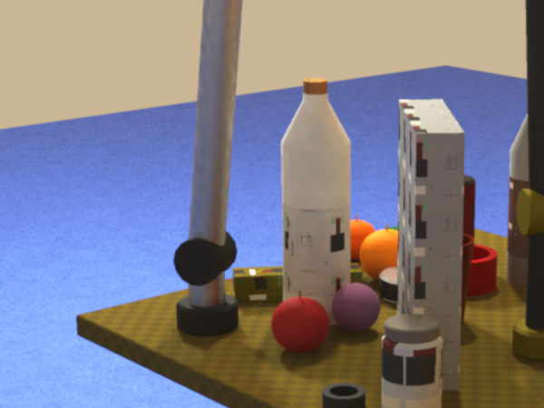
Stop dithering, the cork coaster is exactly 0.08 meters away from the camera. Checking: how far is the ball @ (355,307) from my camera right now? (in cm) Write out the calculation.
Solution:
Physical span: about 5.9 cm
Edge pixels: (332, 307), (379, 307)
Span in pixels = 379 - 332 = 47 px
Focal length: about 1460 px
Distance = focal length * physical span / span in pixels = 1460 * 5.9 / 47 = 183.3 cm
